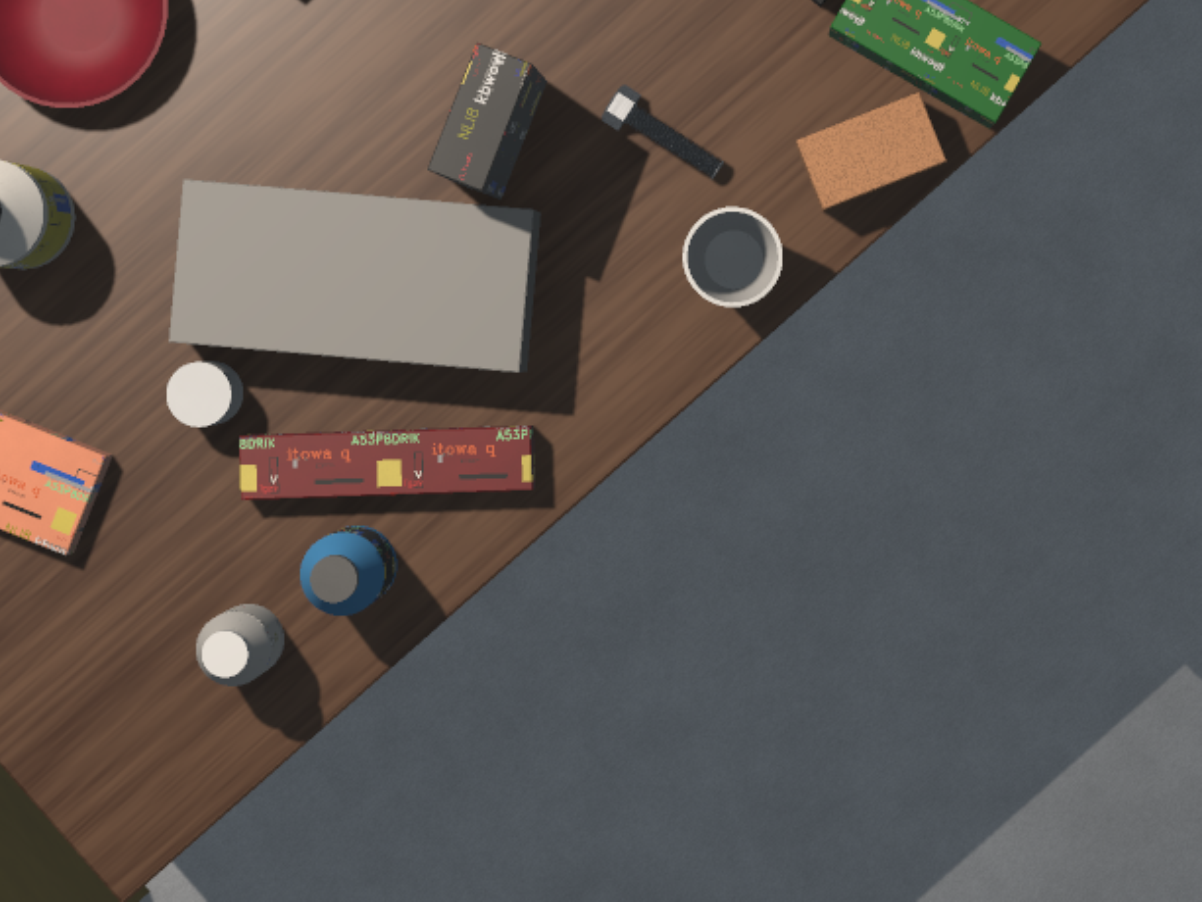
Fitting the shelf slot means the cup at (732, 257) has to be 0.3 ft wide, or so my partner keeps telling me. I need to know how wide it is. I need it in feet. 0.2
